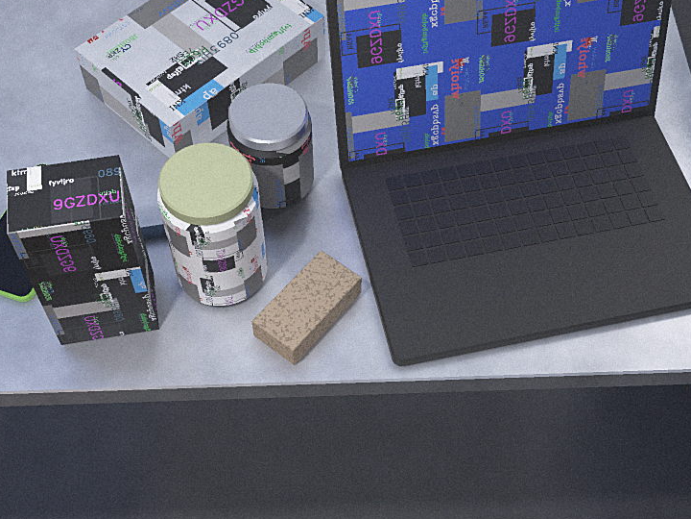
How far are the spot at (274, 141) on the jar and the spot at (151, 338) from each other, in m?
about 0.219 metres
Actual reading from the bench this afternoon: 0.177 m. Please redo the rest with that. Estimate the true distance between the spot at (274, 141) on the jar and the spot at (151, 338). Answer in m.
0.177 metres
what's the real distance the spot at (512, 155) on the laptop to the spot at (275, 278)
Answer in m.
about 0.23 metres
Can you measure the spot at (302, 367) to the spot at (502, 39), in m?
about 0.303 metres
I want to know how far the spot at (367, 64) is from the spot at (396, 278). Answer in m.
about 0.169 metres
